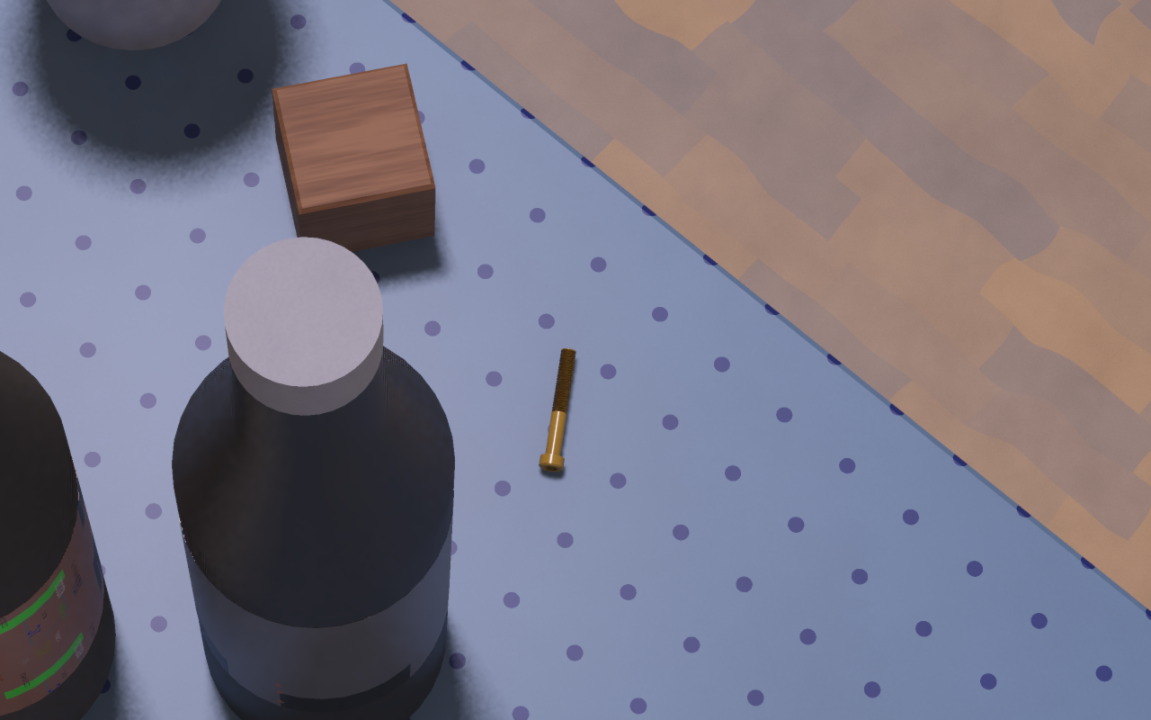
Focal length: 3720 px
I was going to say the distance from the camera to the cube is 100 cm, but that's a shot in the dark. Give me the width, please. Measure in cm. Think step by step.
Depth ≈ 92.4 cm
Edges: (284, 175), (426, 148)
Size in pixels = √((426 - 284)² + (175 - 148)²) = 145 px
Actual size = depth × size in pixels / focal length = 92.4 × 145 / 3720 = 3.6 cm
